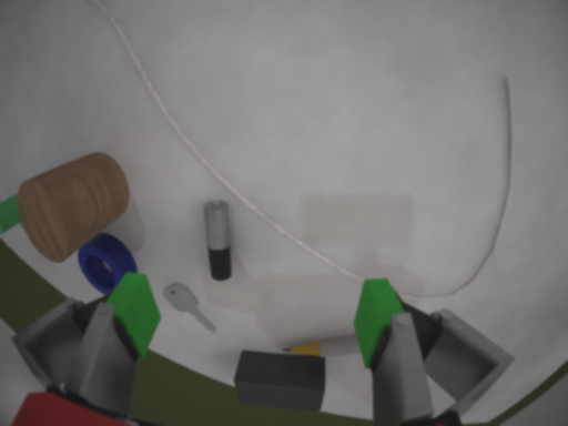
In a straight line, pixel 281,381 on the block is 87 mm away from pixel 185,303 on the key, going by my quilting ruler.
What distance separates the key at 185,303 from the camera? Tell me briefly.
It's 172 mm away.
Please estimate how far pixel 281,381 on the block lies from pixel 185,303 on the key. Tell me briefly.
Straight line: 87 mm.
